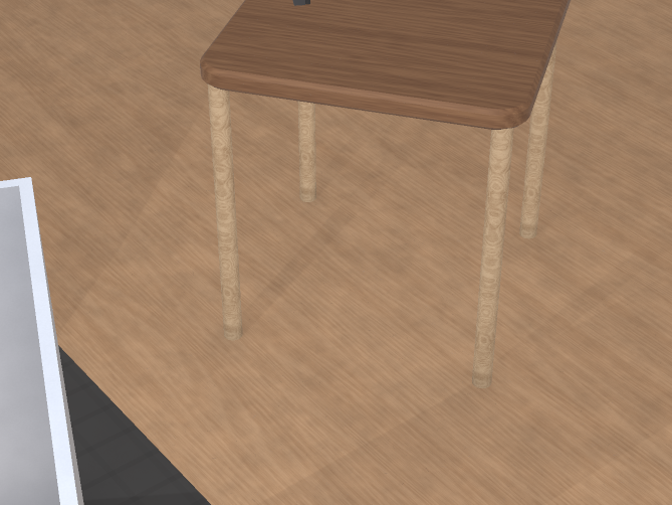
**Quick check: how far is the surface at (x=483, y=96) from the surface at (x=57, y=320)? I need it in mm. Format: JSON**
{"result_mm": 774}

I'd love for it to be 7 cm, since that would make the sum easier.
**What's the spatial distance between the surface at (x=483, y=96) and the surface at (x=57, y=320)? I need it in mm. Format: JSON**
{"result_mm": 774}

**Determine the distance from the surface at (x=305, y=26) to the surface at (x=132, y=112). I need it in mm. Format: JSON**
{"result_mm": 794}

